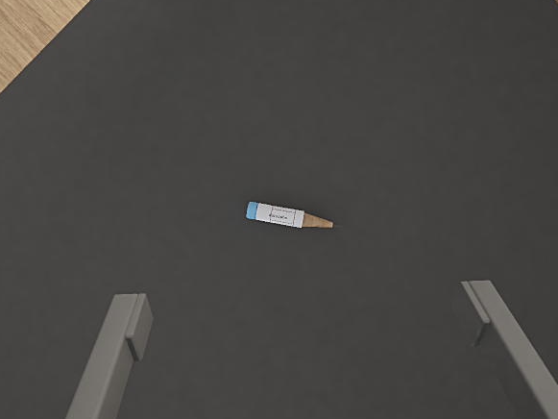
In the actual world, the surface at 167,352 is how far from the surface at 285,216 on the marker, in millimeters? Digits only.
176
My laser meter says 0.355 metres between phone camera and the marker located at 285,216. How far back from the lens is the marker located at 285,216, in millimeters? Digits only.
355
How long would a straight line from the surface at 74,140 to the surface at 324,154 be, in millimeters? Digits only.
239
